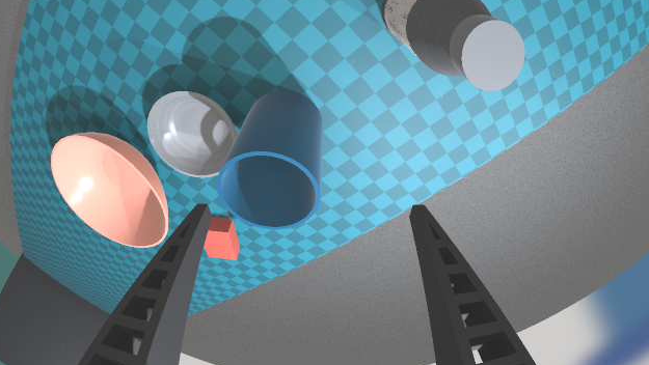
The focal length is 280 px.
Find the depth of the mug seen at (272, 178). The camera is 25 cm from the mug seen at (272, 178).
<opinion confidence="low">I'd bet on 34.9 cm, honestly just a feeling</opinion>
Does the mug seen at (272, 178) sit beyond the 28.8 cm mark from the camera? no
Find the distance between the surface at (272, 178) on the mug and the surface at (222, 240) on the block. 14.5 cm
